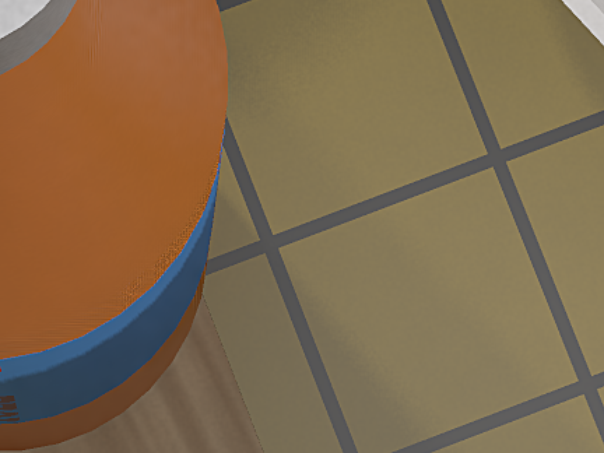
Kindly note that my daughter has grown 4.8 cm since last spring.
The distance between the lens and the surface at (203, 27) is 48 cm.
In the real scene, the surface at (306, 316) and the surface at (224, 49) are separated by 14 cm, point to point.
